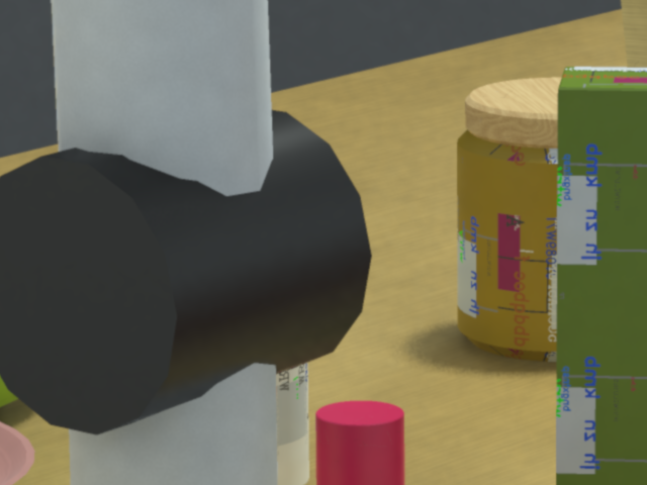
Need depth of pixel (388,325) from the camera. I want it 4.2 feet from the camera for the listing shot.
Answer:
About 5.7 feet
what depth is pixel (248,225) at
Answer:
About 4 feet
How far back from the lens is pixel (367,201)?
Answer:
About 6.5 feet
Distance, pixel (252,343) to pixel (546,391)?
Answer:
About 1.5 feet
